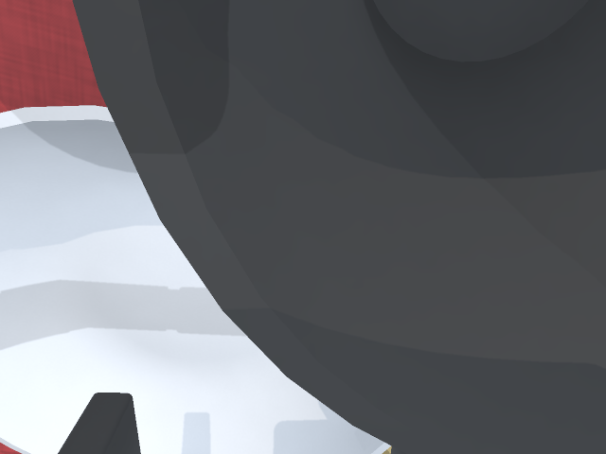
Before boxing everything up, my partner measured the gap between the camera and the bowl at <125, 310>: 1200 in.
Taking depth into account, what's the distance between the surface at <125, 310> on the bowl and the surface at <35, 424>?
~2.3 in
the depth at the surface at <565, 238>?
~2.6 in
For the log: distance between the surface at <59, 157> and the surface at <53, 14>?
~1.4 in
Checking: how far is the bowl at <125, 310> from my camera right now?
It looks closer to 6.7 in, so I'd double-check that 1200 in.
